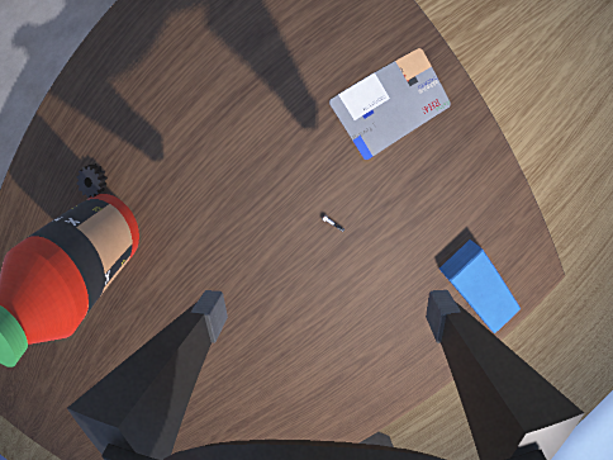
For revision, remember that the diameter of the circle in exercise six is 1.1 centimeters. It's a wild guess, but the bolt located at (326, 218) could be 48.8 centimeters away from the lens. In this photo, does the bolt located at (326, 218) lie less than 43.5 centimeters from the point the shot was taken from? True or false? True.
